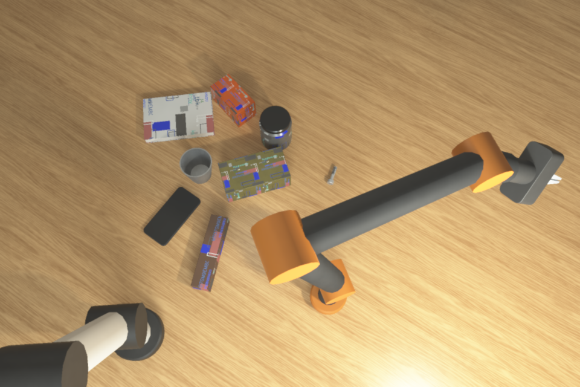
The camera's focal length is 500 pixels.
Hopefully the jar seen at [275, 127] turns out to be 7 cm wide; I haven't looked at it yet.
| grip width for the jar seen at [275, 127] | 8 cm. |
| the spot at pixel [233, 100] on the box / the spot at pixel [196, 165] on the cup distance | 21 cm. |
